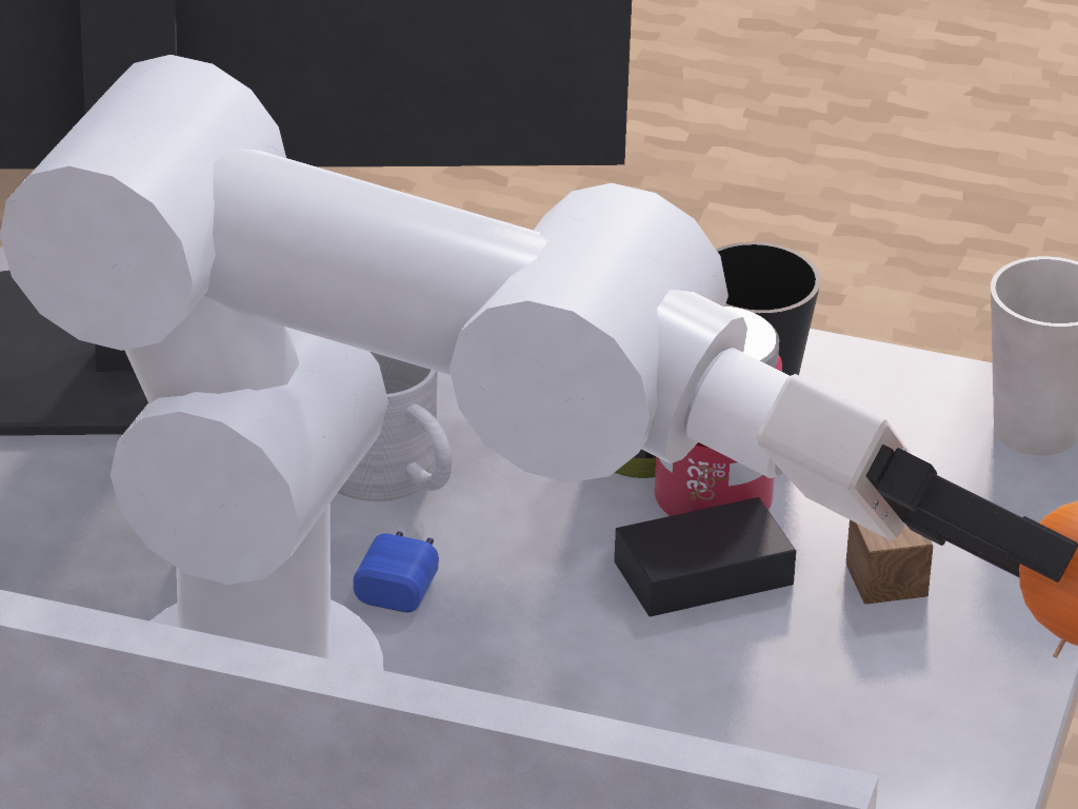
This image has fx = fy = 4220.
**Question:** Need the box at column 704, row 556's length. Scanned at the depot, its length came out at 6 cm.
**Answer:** 6 cm

